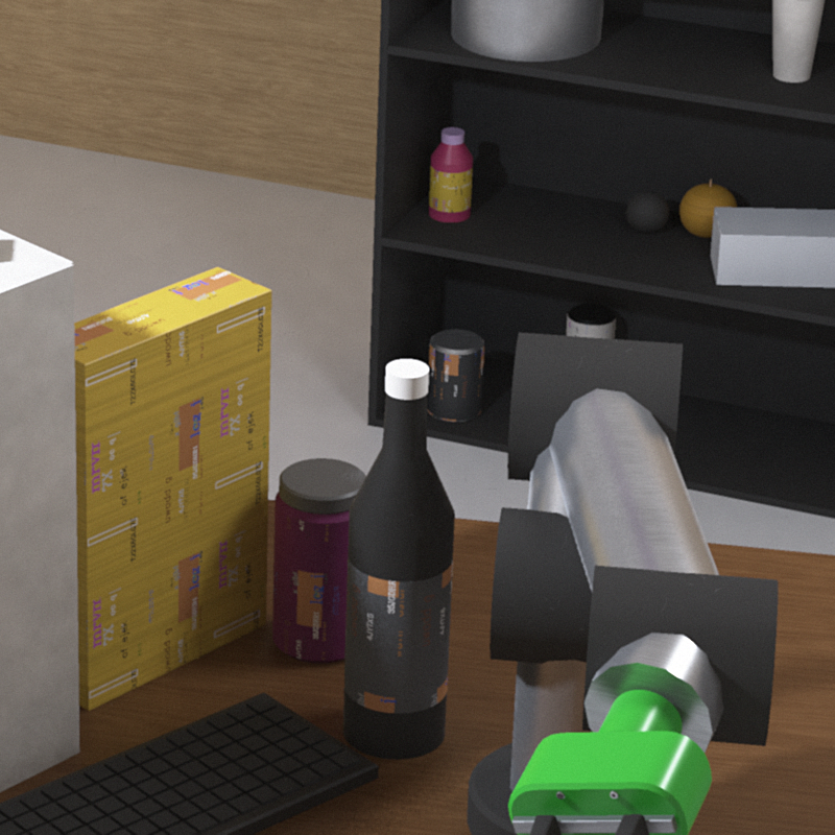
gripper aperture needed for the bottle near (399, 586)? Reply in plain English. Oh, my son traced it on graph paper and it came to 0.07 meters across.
Based on your figure, 0.07 meters.
